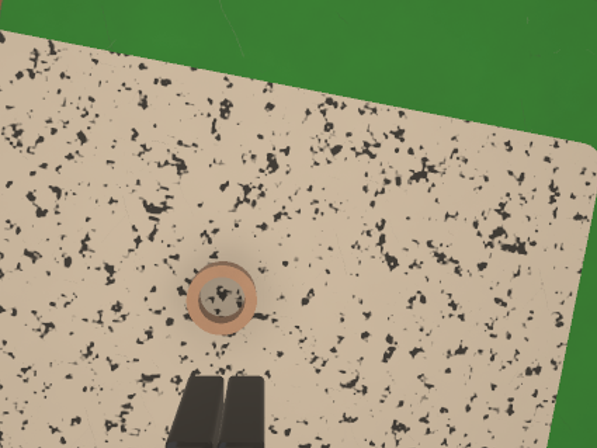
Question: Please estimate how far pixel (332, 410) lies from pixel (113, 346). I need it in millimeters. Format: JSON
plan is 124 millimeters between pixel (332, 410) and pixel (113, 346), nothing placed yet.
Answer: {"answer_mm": 165}

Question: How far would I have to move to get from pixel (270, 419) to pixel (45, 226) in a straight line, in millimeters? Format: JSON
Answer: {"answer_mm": 212}

